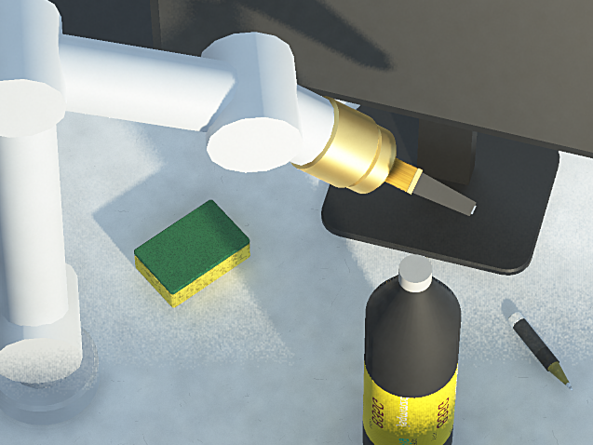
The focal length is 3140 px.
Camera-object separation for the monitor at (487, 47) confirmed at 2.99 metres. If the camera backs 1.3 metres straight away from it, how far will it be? 4.29 metres
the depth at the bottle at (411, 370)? about 2.87 metres
